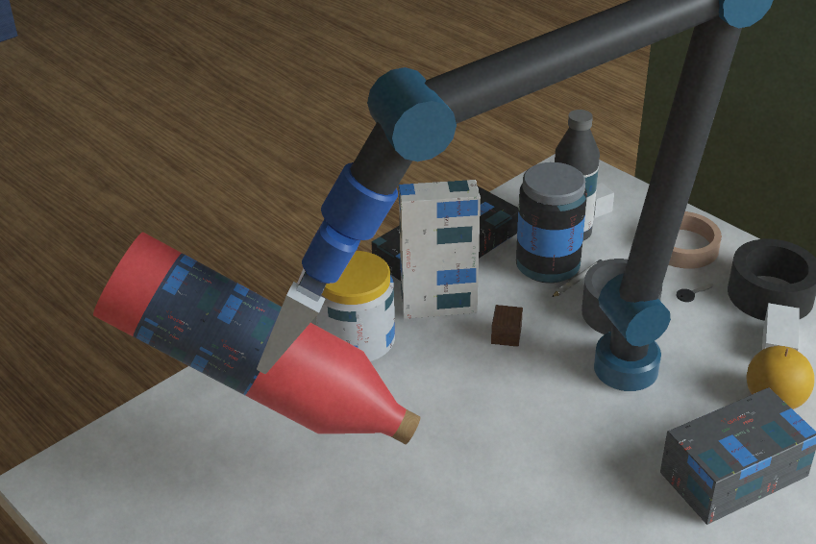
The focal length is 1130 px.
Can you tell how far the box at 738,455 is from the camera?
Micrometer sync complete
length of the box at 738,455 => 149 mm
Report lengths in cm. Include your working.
Actual size ≈ 14.9 cm (given)
Opposite edges: (672, 485), (804, 421)
Size in pixels = √((804 − 672)² + (485 − 421)²) = 147 px
Distance from the camera = focal length × actual size ÷ size in pixels = 1130 × 14.9 ÷ 147 = 114.5 cm
